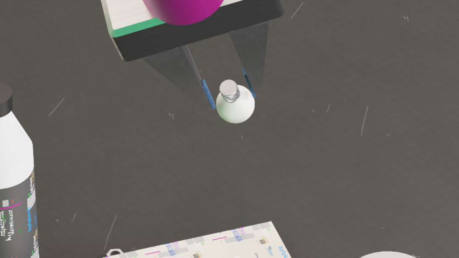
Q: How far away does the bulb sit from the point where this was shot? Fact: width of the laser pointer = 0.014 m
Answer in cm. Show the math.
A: True size: about 2.5 cm
Edge pixels: (218, 95), (252, 112)
Size in pixels = sqrt((252 - 218)^2 + (112 - 95)^2) = 38 px
Focal length: about 2130 px
Depth = focal length * true size / size in pixels = 2130 * 2.5 / 38 = 140.1 cm
